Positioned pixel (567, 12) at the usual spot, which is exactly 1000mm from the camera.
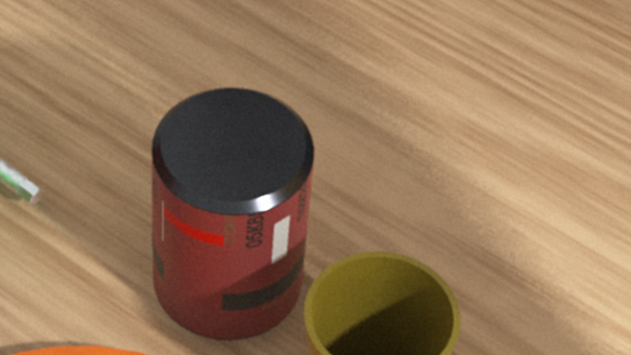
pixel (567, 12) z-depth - 1000mm
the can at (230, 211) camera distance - 782mm
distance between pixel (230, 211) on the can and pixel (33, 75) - 211mm
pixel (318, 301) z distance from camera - 792mm
